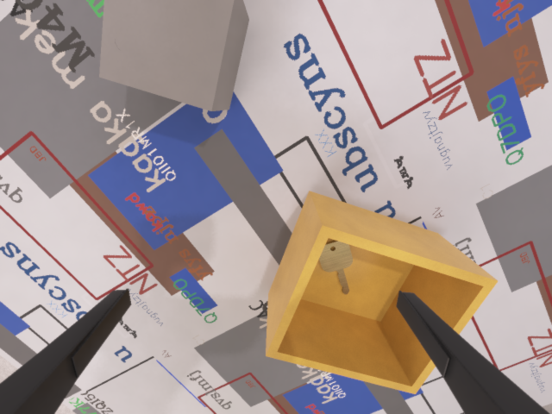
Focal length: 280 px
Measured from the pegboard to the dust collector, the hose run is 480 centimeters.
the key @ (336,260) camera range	21.7 centimeters
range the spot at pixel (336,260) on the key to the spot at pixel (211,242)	10 centimeters
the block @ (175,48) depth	12.5 centimeters
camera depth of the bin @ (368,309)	23.8 centimeters
